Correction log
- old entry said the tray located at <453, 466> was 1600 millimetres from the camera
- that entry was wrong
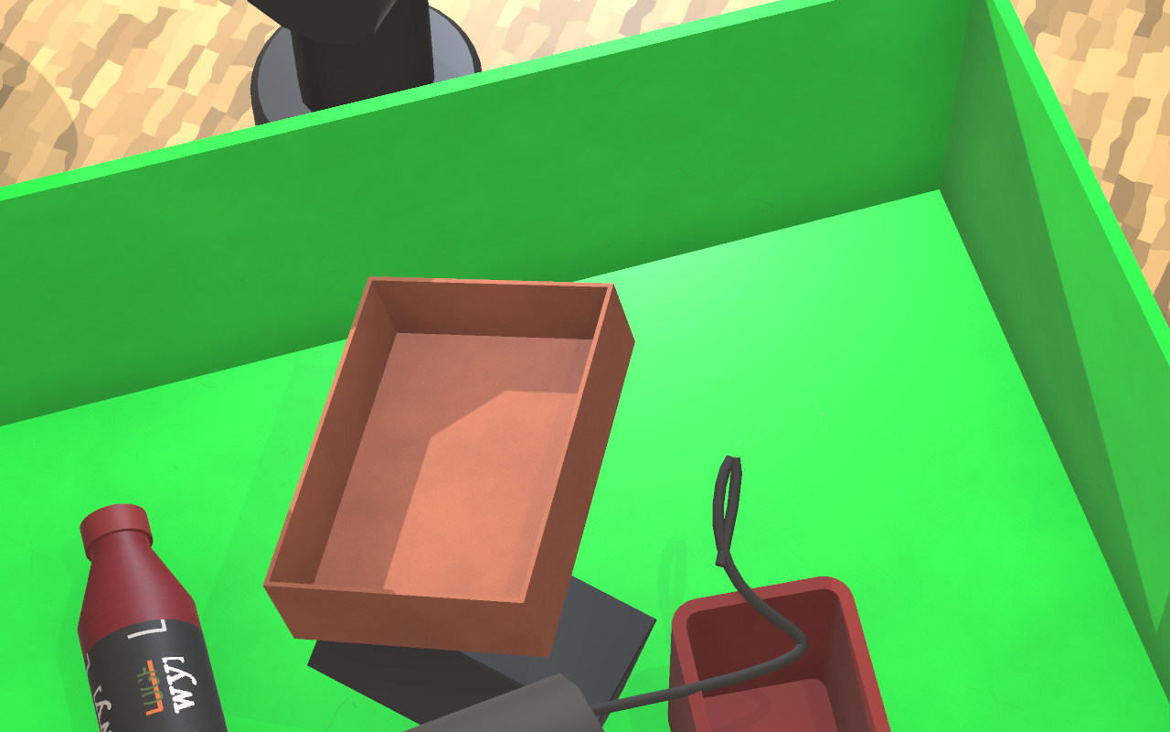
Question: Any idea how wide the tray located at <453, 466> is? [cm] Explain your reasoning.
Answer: Distance from the camera ≈ 116.7 cm
Opposite edges: (318, 424), (591, 498)
Apparent size = √((591 − 318)² + (498 − 424)²) = 283 px
Focal length ≈ 2870 px
Actual size = distance from the camera × apparent size / focal length = 116.7 × 283 / 2870 = 11.5 cm
